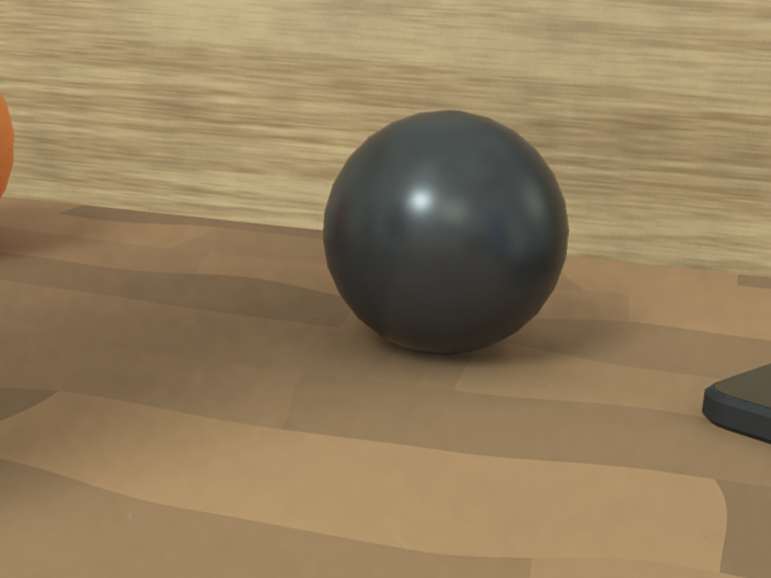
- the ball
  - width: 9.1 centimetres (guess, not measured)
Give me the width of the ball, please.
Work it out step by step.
Depth ≈ 29.0 cm
Edges: (336, 177), (555, 287)
Size in pixels = √((555 − 336)² + (287 − 177)²) = 245 px
Focal length ≈ 1100 px
Actual size = depth × size in pixels / focal length = 29.0 × 245 / 1100 = 6.5 cm
